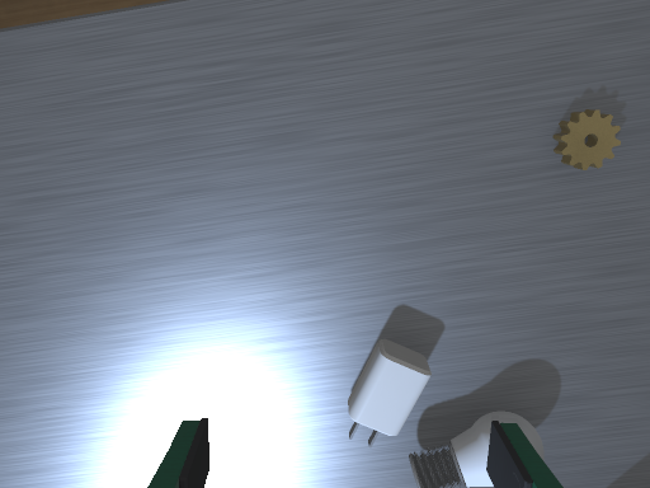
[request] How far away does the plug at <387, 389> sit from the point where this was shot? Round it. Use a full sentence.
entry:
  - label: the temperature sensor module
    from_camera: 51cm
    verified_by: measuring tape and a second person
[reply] Seen from the camera, the plug at <387, 389> lies at a depth of 29cm.
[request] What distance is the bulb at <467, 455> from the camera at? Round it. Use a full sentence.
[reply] In camera coordinates, the bulb at <467, 455> has a depth of 29cm.
